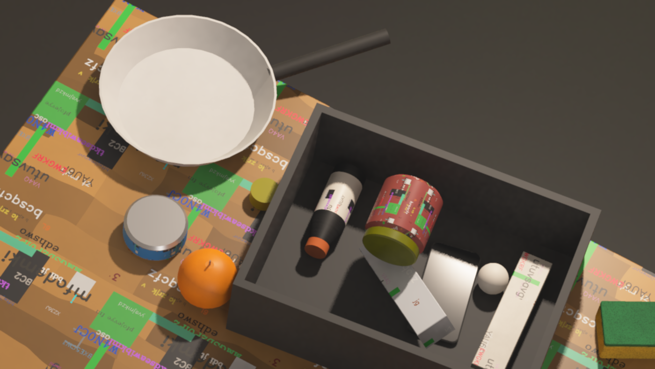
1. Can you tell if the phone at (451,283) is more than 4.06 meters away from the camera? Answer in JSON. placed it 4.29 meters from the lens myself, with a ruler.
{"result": true}
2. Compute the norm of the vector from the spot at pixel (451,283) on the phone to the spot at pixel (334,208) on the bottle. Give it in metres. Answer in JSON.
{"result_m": 0.21}
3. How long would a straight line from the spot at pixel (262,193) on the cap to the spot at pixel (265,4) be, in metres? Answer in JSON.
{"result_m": 1.32}
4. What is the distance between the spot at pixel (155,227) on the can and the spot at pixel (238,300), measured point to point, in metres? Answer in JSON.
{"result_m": 0.2}
